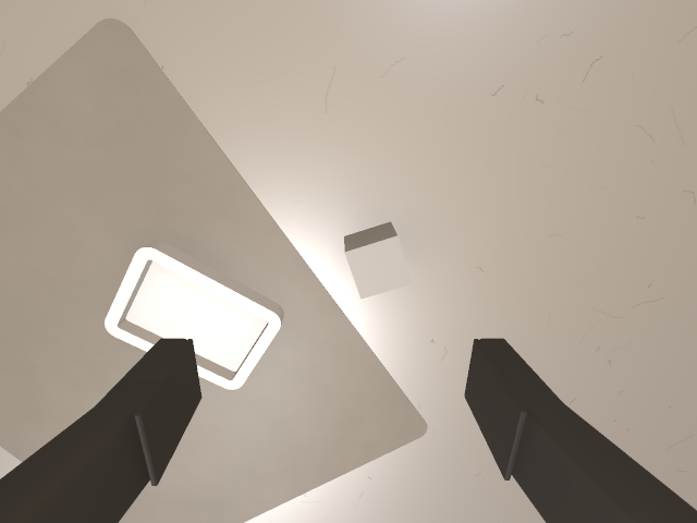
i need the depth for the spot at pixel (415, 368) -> Roughly 241 millimeters.
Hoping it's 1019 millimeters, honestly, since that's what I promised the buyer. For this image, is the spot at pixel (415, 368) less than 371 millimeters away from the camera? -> Yep.
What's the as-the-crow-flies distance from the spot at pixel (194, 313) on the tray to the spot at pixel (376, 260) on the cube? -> Roughly 123 millimeters.
